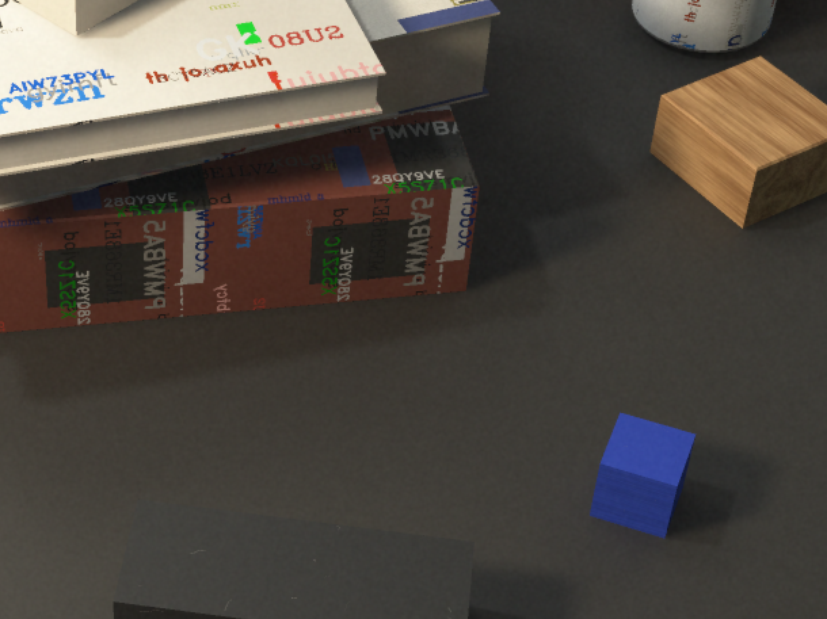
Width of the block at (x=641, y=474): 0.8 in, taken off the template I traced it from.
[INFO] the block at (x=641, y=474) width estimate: 0.8 in
